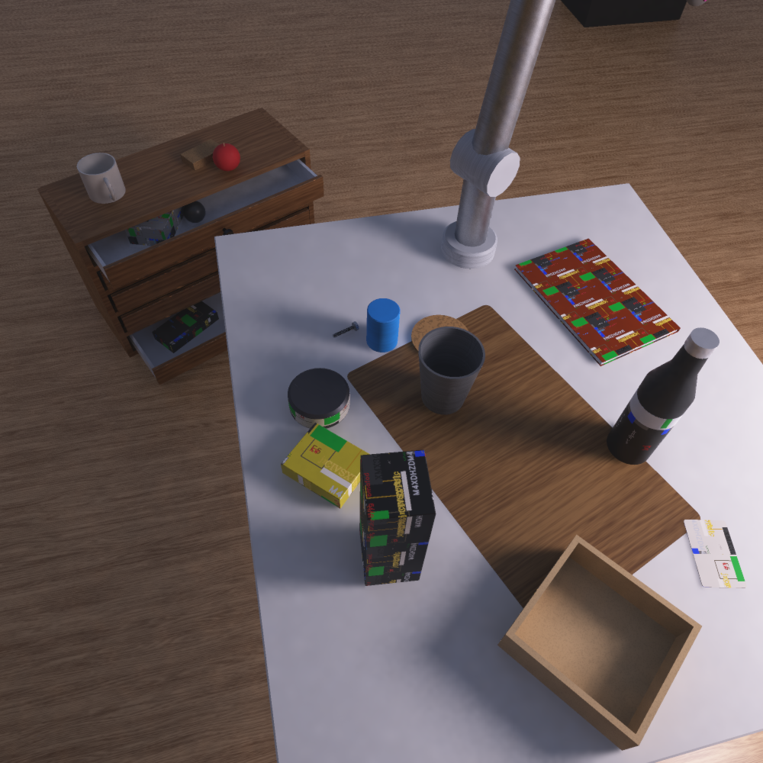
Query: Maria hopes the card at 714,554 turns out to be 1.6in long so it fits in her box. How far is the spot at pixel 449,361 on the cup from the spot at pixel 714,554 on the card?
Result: 16.2in.
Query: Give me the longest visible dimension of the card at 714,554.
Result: 3.3in.
